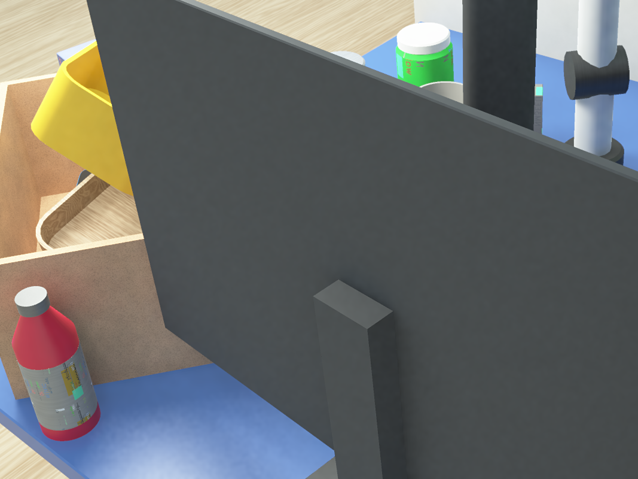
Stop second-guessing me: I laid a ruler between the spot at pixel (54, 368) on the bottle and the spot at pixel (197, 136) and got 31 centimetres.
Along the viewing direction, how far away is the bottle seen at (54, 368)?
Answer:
The depth is 103.5 centimetres.
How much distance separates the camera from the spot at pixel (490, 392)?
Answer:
It's 72 centimetres away.
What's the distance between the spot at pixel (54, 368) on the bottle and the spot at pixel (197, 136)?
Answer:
31 centimetres, as you mentioned.
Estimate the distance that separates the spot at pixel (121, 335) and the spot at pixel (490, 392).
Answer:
Straight line: 50.5 centimetres.
